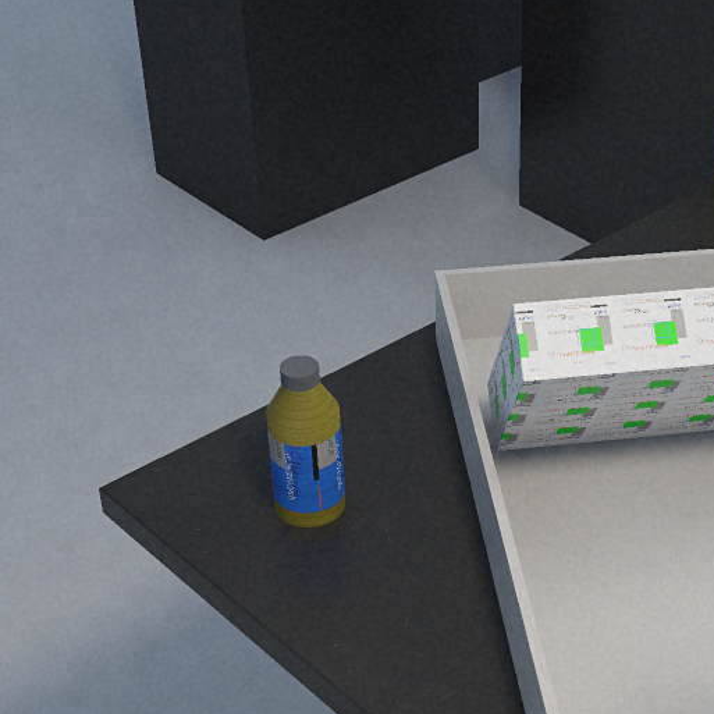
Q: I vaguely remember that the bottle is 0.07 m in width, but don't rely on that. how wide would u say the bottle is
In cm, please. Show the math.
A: Distance from the camera ≈ 128.1 cm
Edges: (269, 444), (339, 438)
Size in the image = √((339 - 269)² + (444 - 438)²) = 70 px
Focal length ≈ 1650 px
Real size = distance from the camera · size in the image / focal length = 128.1 · 70 / 1650 = 5.4 cm
